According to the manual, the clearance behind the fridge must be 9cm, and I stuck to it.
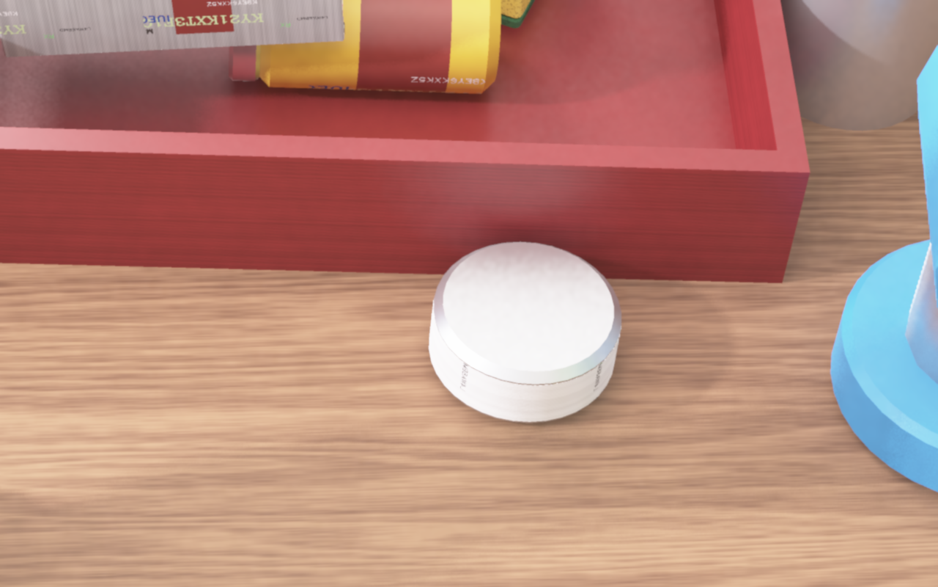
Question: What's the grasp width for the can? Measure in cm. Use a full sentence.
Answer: The can has a width of 8cm.

